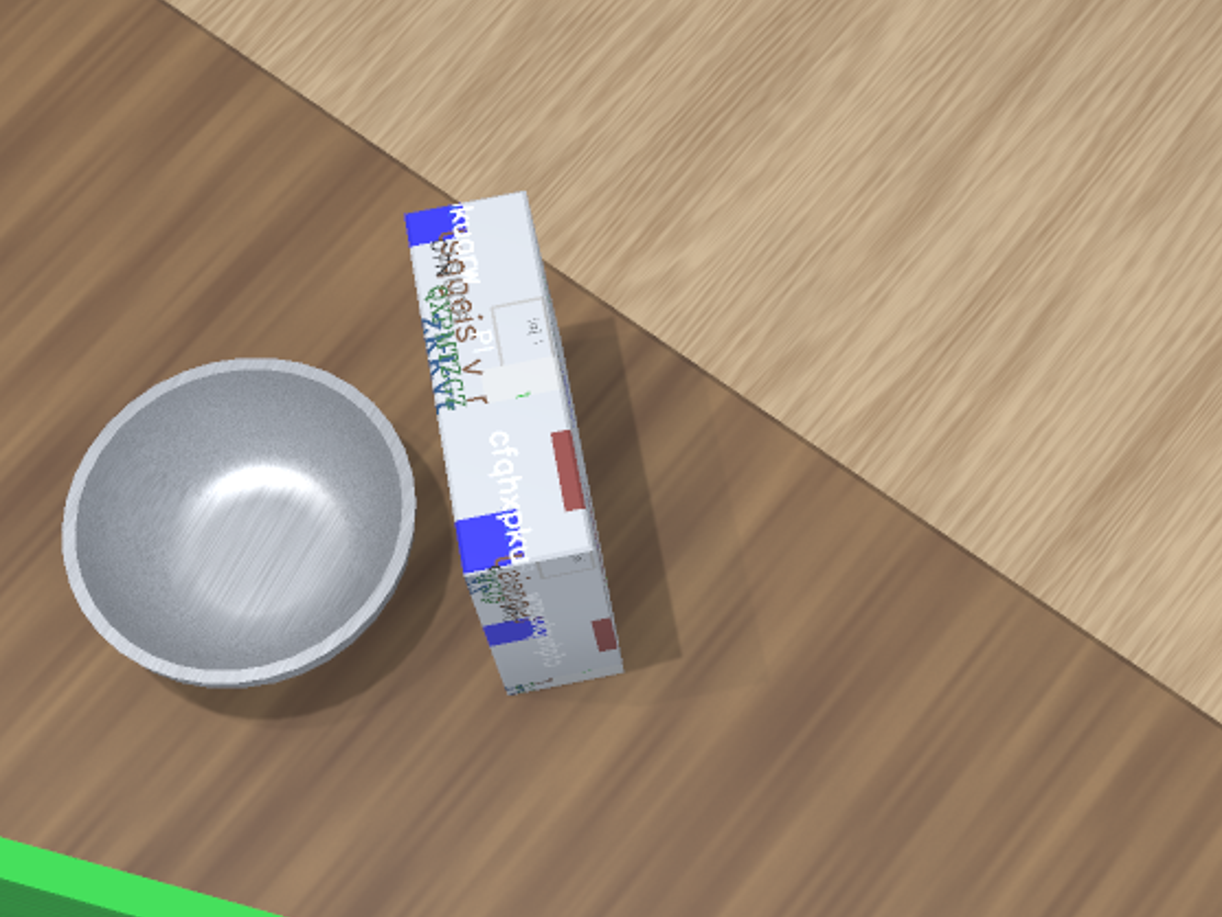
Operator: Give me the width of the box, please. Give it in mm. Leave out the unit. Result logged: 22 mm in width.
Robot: 22
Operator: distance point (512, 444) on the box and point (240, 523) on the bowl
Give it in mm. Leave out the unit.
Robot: 78
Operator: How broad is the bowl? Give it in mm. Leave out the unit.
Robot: 62
